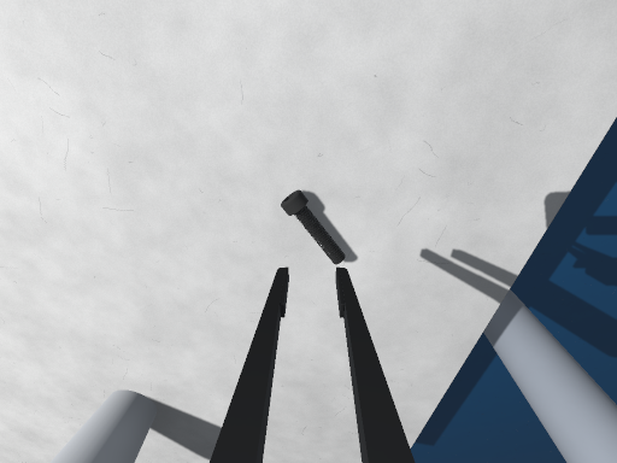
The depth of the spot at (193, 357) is 24.9 centimetres.
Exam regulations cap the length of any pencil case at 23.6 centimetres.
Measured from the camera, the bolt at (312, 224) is 16.4 centimetres away.
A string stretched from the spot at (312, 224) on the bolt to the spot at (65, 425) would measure 41.9 centimetres.
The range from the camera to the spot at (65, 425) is 32.7 centimetres.
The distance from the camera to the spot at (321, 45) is 13.3 centimetres.
